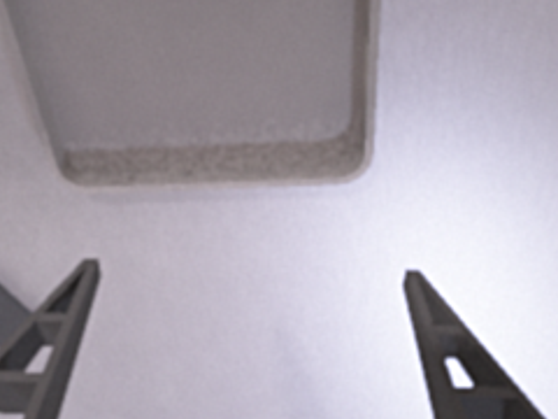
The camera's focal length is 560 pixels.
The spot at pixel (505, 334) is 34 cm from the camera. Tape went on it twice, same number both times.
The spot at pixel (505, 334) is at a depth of 34 cm.
